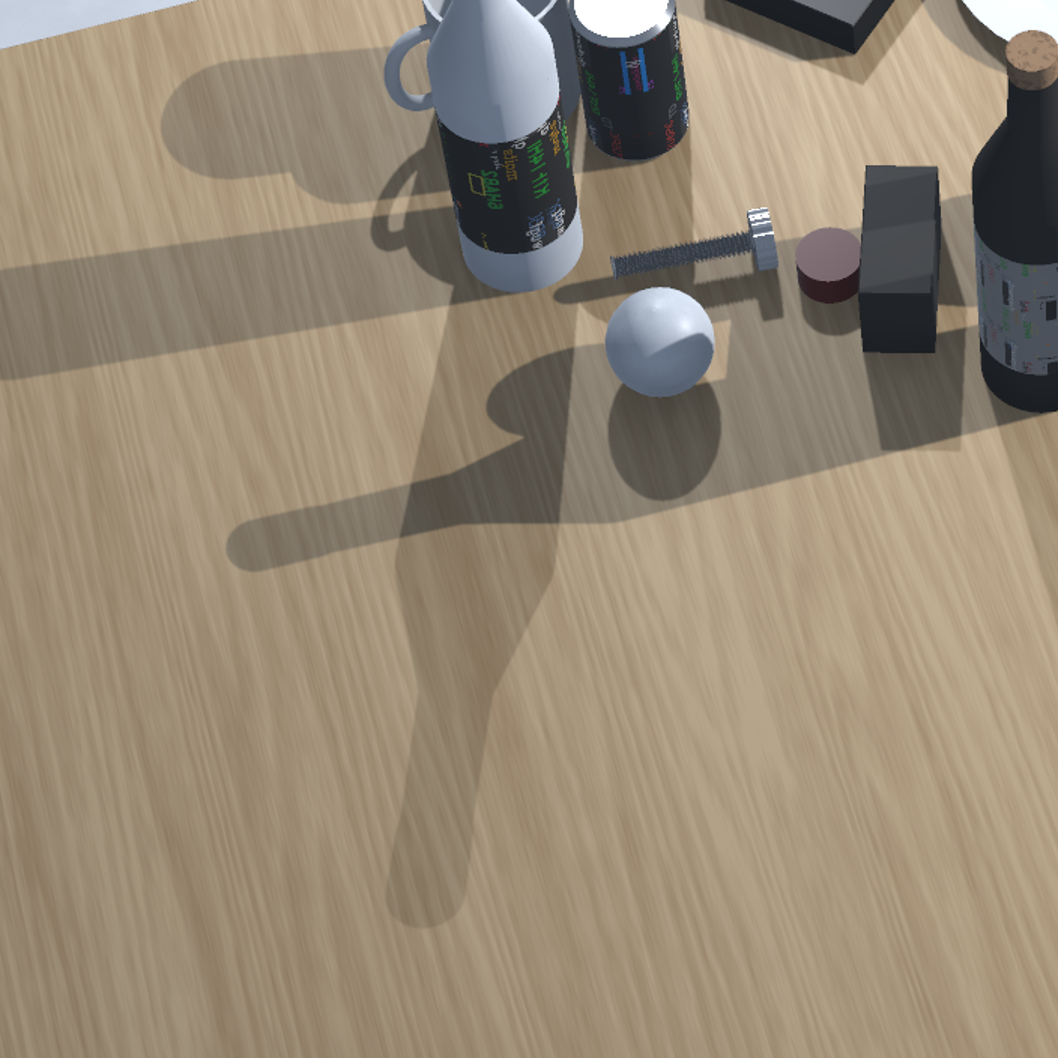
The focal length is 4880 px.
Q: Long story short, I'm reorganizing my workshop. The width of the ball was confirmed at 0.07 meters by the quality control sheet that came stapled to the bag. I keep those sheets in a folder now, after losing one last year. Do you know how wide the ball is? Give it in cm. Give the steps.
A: Physical size = 7.0 cm (your figure)
So the width is 7.0 cm.
